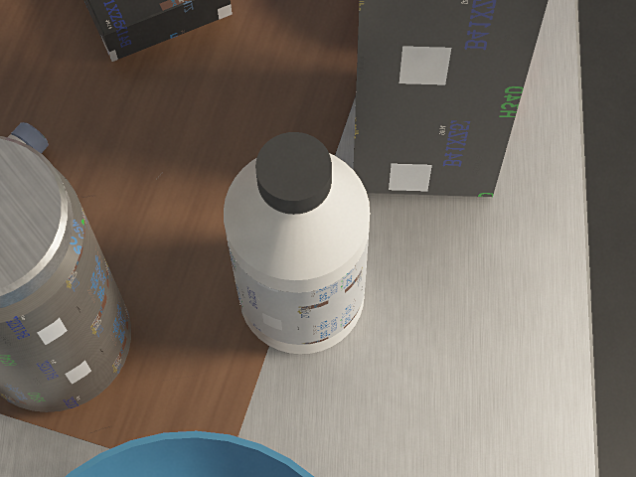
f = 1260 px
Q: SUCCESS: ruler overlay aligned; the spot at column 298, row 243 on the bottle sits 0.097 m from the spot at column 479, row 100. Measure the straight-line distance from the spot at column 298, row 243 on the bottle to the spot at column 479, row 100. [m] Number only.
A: 0.097
